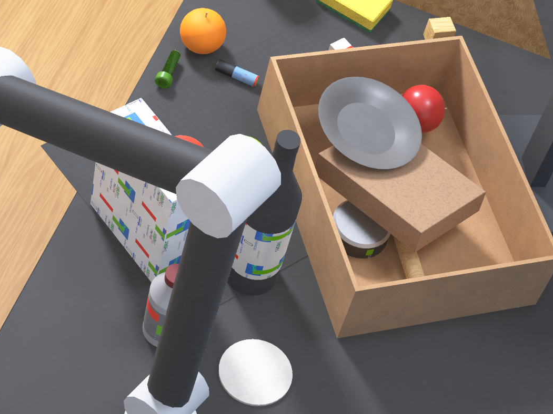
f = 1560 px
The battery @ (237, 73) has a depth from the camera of 2.34 metres.
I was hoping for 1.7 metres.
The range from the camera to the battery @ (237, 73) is 2.34 metres.
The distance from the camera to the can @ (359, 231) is 2.18 metres.
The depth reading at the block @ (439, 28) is 2.43 metres.
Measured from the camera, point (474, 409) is 2.09 metres away.
